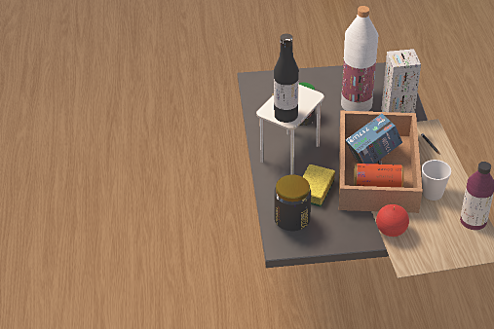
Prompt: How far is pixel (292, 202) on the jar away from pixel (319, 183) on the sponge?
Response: Around 0.5ft.

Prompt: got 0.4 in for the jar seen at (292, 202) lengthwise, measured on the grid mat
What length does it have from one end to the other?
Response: I think there's been a mix-up: it looks like 0.4ft, not 0.4 in.

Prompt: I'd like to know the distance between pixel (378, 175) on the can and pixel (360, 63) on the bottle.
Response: 1.1ft

